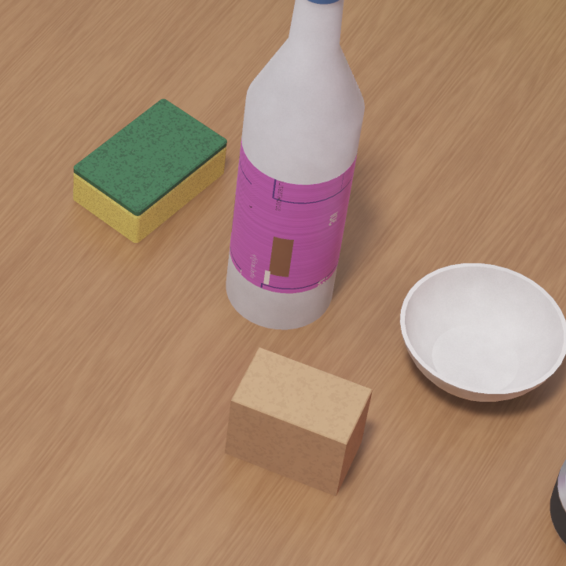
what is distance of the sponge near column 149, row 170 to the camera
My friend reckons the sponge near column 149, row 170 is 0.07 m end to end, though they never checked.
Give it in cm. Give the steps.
Physical size: about 10.6 cm
Endpoints: (93, 214), (203, 125)
Apparent size = sqrt((203 - 93)^2 + (214 - 125)^2) = 141 px
Focal length: about 1980 px
Distance from the camera = focal length * physical size / apparent size = 1980 * 10.6 / 141 = 148.9 cm
